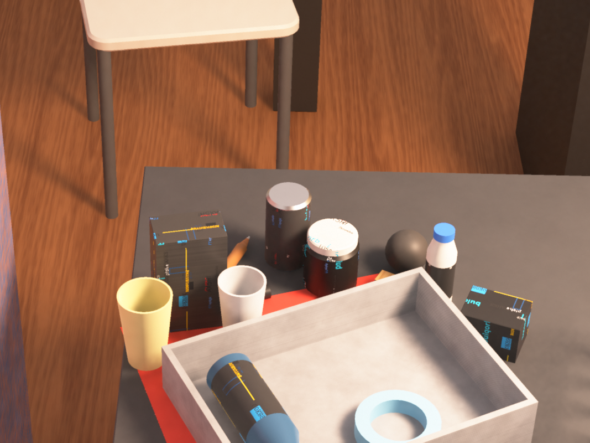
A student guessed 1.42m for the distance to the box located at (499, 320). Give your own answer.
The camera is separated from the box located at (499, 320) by 2.22m.
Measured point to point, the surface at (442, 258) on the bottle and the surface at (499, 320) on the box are 0.12m apart.
